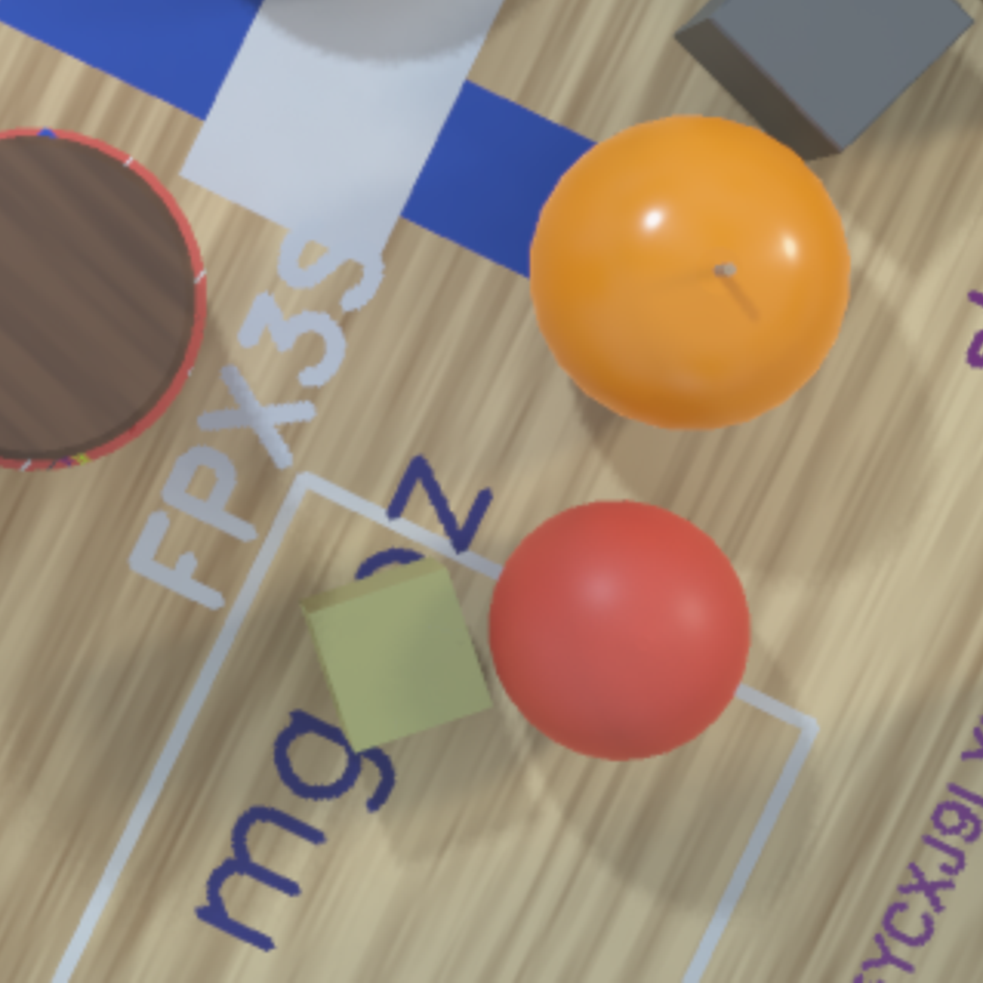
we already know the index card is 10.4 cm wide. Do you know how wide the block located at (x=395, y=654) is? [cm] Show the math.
Depth ≈ 63.2 cm
Endpoints: (325, 677), (465, 630)
Size in the image = √((465 − 325)² + (677 − 630)²) = 148 px
Focal length ≈ 2900 px
True size = depth × size in the image ÷ focal length = 63.2 × 148 ÷ 2900 = 3.2 cm
